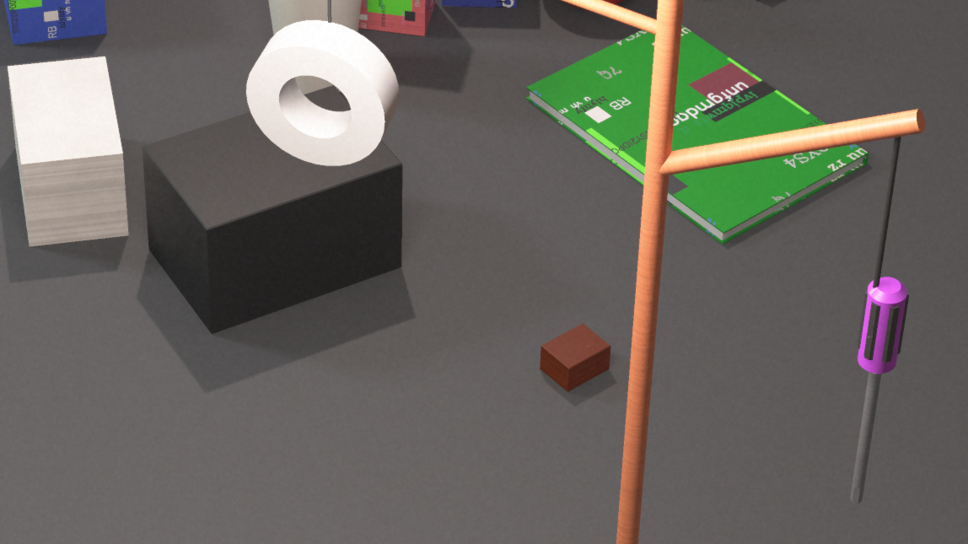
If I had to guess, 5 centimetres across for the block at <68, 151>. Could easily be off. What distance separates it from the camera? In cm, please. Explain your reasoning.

Physical span: about 5.9 cm
Endpoints: (17, 156), (120, 145)
Apparent span = sqrt((120 - 17)^2 + (156 - 145)^2) = 104 px
Focal length: about 2940 px
Depth = focal length * physical span / apparent span = 2940 * 5.9 / 104 = 166.8 cm
